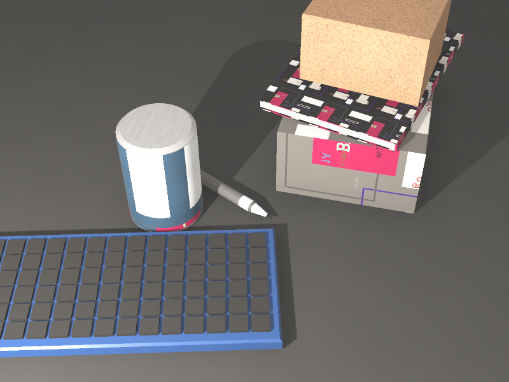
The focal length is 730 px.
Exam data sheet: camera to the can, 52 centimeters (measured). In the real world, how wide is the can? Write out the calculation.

Distance from the camera ≈ 52.0 cm (as stated)
Endpoints: (122, 170), (199, 164)
Apparent size = √((199 - 122)² + (170 - 164)²) = 77 px
True size = distance from the camera × apparent size / focal length = 52.0 × 77 / 730 = 5.5 cm
